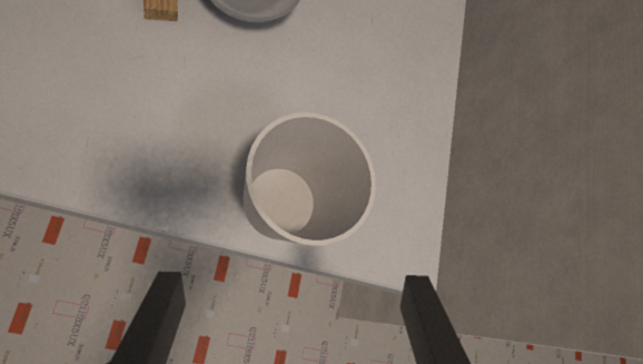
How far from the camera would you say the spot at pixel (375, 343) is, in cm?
The spot at pixel (375, 343) sits about 110.3 cm away.
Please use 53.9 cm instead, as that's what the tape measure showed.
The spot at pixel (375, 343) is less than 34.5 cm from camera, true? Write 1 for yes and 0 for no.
0
